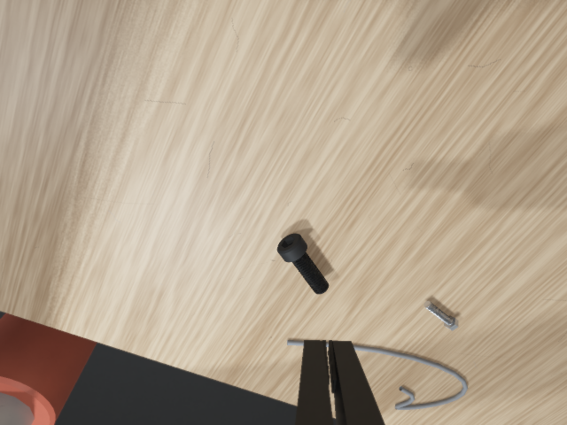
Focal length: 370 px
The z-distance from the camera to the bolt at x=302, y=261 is 24.2 cm.
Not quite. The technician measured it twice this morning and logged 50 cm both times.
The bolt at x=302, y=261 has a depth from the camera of 50 cm.
